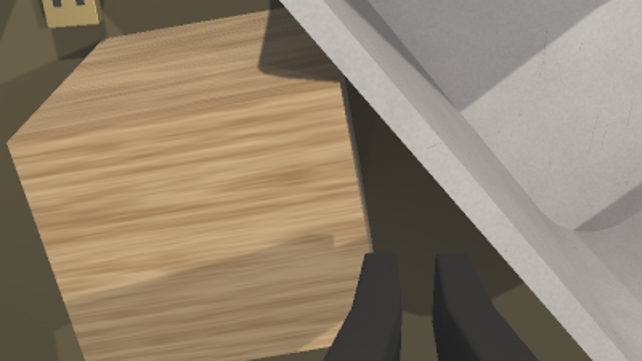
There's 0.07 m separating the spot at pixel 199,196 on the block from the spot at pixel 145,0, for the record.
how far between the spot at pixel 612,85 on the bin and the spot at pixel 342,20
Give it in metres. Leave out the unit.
0.09
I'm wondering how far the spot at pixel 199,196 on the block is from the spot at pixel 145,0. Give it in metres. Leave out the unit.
0.07
